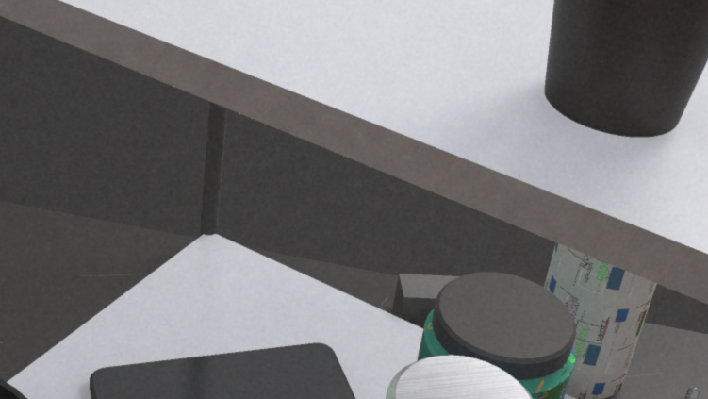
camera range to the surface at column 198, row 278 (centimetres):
77.3
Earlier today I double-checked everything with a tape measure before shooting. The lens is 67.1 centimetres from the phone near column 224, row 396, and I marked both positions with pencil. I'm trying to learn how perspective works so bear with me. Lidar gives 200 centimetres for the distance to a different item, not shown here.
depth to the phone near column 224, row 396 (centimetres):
67.1
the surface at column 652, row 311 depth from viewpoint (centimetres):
221.5
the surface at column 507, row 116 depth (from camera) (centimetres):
42.2
